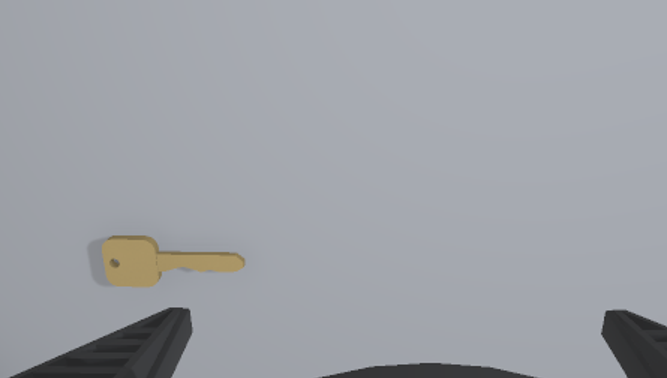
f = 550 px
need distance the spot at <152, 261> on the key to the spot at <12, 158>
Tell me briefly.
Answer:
My estimate is 6.3 centimeters.
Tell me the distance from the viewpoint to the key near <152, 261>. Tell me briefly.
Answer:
22.1 centimeters from the camera.
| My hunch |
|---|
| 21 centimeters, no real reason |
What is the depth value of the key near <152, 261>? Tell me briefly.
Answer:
That's 22.1 centimeters.
